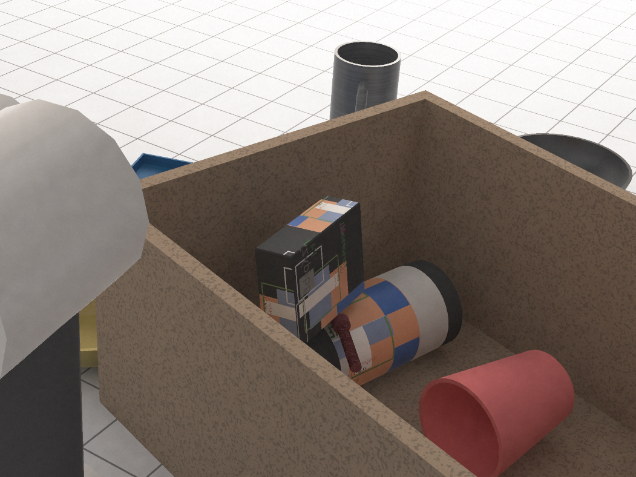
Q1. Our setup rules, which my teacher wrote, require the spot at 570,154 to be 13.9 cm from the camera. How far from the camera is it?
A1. 117.6 cm.

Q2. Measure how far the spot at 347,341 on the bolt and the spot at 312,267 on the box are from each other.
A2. 6.2 cm.

